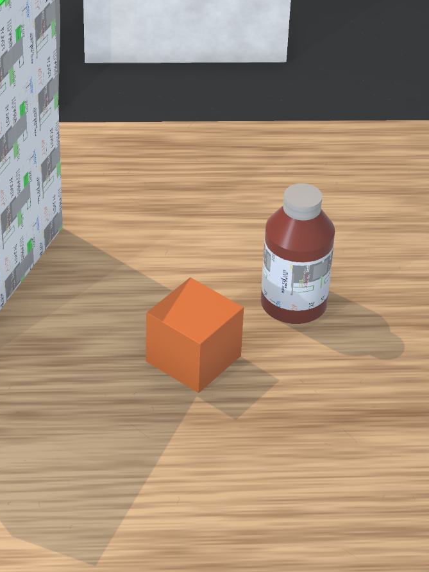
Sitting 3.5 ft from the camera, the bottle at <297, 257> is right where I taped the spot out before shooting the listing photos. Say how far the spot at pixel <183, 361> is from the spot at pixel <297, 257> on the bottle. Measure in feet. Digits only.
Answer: 0.3
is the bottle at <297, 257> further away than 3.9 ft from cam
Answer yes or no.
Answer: No.
